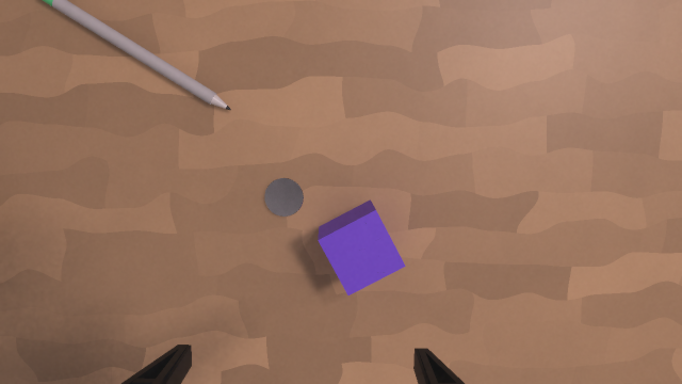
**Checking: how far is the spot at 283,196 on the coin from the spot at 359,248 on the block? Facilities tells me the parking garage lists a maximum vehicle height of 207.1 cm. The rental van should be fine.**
5.9 cm

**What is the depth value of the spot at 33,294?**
30.3 cm

